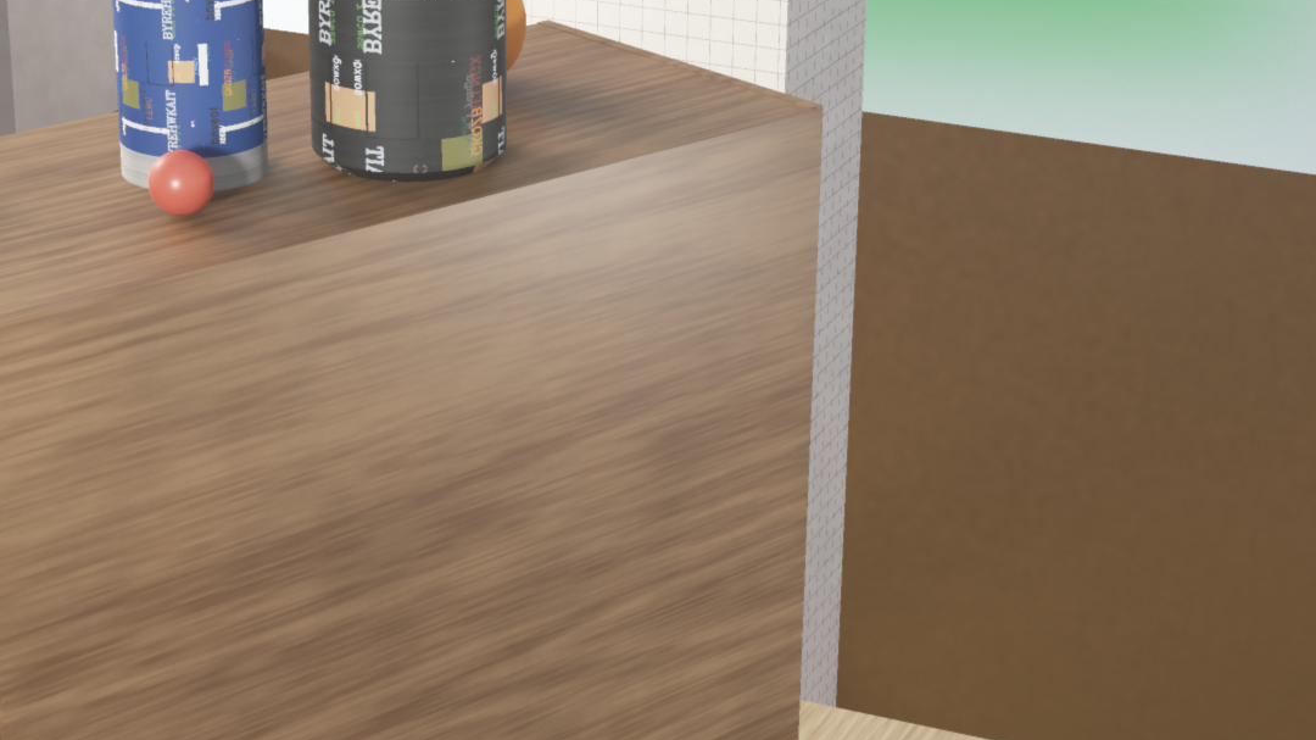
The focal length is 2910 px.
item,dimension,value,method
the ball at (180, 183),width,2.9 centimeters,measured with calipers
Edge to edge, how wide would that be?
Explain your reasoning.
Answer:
Actual span ~ 2.9 cm (from the question)
No estimate is needed, so the answer is 2.9 cm.
